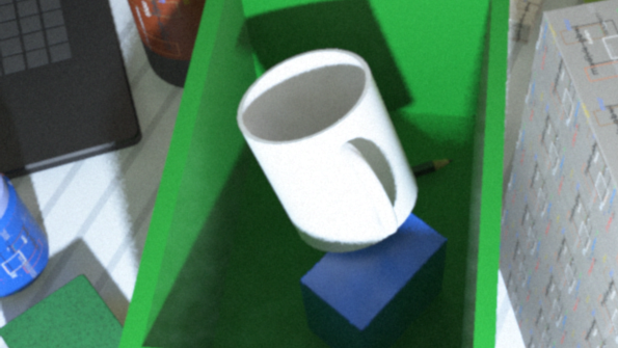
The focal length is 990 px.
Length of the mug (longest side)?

approx. 0.131 metres

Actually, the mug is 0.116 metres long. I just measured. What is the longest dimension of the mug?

0.116 metres

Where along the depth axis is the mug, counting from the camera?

approx. 0.52 metres

